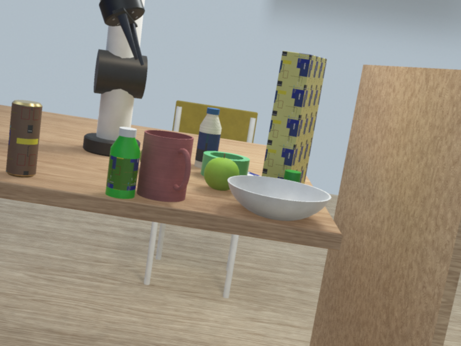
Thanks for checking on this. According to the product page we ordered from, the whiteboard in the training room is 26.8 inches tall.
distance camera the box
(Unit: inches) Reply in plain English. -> Roughly 49.3 inches.
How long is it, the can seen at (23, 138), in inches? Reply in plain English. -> Looks like 5.4 inches.
